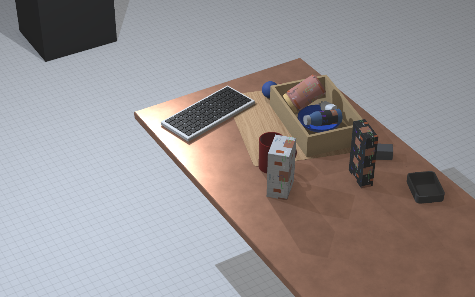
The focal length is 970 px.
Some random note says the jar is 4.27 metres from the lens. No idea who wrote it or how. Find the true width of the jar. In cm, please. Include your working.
Depth ~ 309.3 cm
Edge pixels: (298, 84), (310, 103)
Span in pixels = sqrt((310 - 298)**2 + (103 - 84)**2) = 22 px
Real span = depth * span in pixels / focal length = 309.3 * 22 / 970 = 7.0 cm
